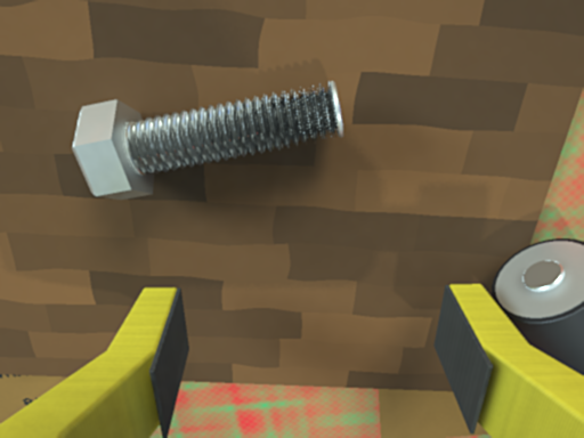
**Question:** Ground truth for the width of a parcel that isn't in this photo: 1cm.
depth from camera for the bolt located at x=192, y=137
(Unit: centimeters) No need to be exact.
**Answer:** 9cm.

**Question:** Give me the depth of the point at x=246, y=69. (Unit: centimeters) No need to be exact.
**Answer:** 10cm.

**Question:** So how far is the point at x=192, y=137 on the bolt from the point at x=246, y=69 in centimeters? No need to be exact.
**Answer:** 2cm.

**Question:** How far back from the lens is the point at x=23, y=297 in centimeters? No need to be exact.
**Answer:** 13cm.

